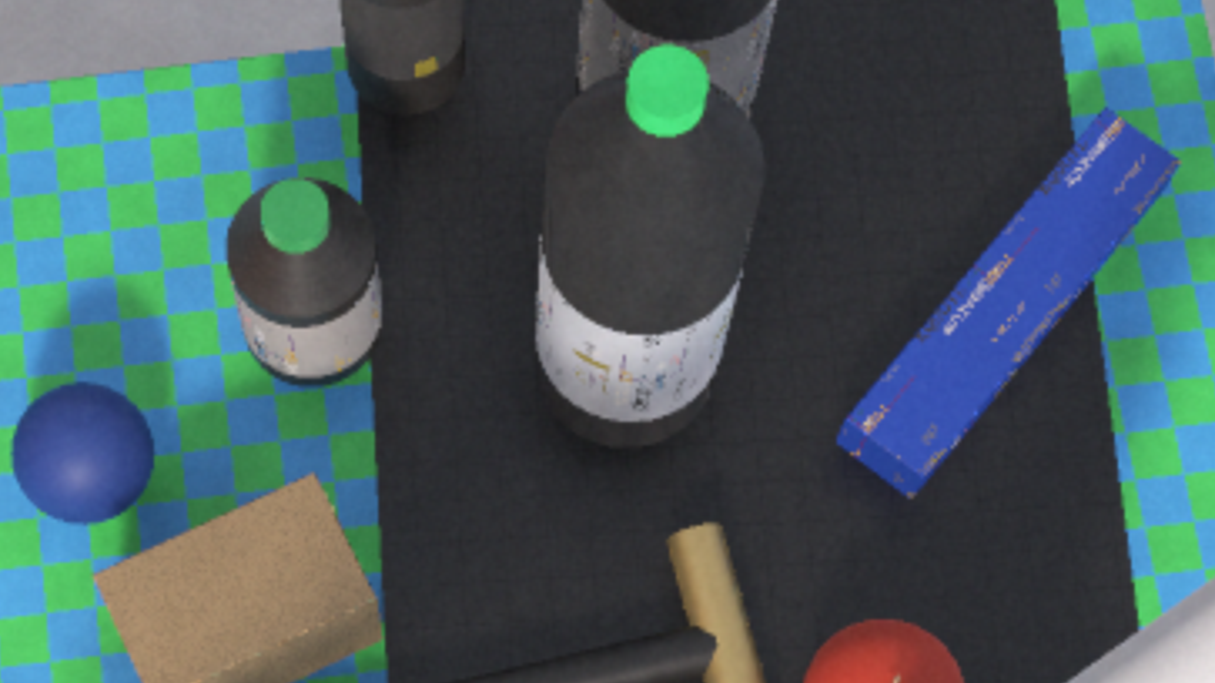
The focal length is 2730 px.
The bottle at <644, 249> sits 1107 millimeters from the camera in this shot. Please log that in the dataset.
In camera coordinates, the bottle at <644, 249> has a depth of 1107 millimeters.
